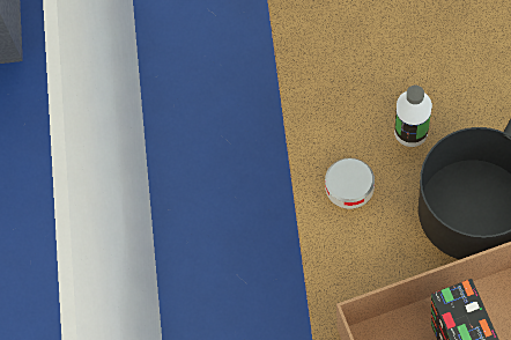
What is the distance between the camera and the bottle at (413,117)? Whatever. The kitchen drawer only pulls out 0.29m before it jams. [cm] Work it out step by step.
Actual size ≈ 5.7 cm
Opposite edges: (395, 114), (429, 117)
Size in pixels = √((429 - 395)² + (117 - 114)²) = 34 px
Focal length ≈ 1220 px
Depth = focal length · actual size / size in pixels = 1220 · 5.7 / 34 = 204.5 cm
